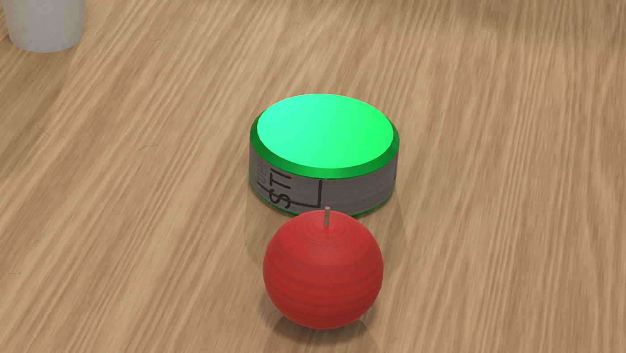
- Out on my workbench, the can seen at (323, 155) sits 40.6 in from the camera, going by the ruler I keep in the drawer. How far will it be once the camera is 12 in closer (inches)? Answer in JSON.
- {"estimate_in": 28.6}
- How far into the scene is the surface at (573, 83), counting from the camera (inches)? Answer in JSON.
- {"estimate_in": 48.4}
